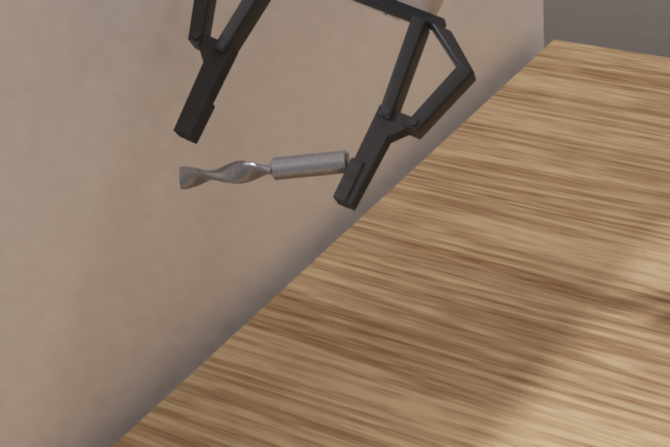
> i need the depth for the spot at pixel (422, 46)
About 29.2 inches.
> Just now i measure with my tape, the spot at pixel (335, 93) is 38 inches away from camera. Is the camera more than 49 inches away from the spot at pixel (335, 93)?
No.
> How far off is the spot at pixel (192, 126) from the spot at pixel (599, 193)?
About 14.2 inches.
